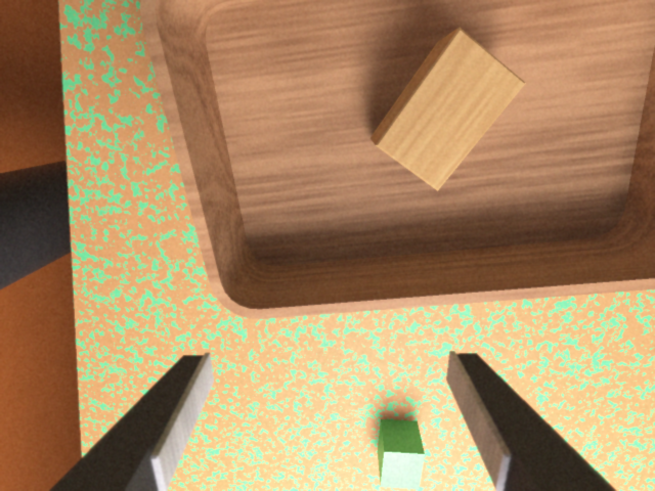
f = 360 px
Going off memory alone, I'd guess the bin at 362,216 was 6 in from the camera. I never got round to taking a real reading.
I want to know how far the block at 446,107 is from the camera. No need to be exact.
6 in
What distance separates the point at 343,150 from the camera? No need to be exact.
8 in
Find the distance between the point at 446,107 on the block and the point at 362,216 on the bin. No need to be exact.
3 in
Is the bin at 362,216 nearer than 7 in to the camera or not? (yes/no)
no
